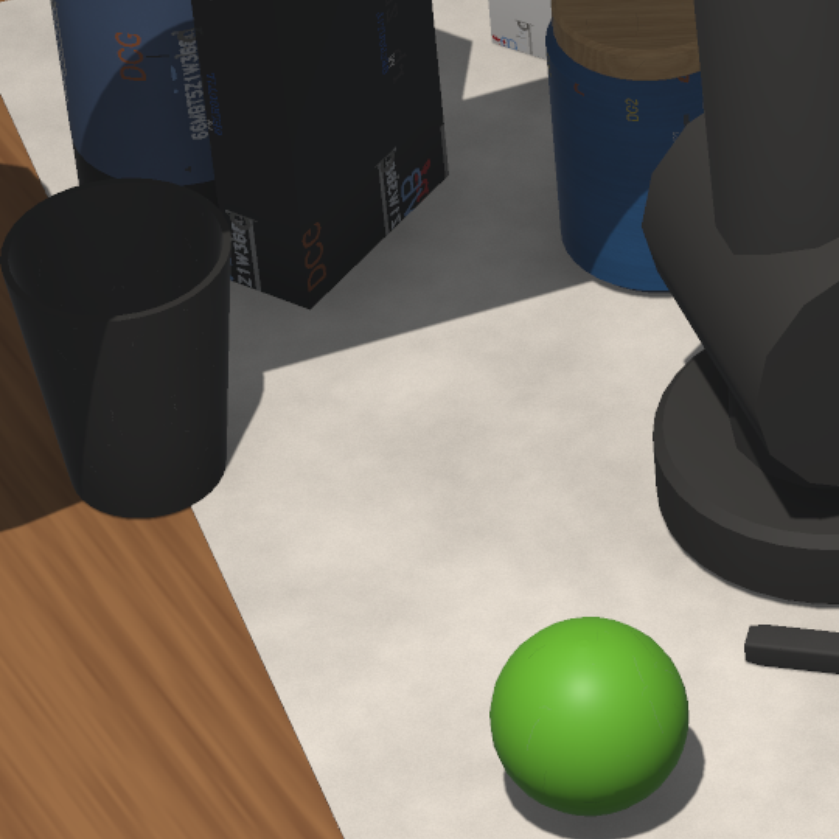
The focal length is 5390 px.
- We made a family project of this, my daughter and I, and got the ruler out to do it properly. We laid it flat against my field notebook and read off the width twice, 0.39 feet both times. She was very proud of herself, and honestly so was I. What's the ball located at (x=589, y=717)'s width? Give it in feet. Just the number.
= 0.2
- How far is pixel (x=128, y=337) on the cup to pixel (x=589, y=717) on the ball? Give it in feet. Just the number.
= 0.8
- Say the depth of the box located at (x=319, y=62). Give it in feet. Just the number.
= 6.9
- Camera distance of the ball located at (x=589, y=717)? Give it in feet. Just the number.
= 6.2
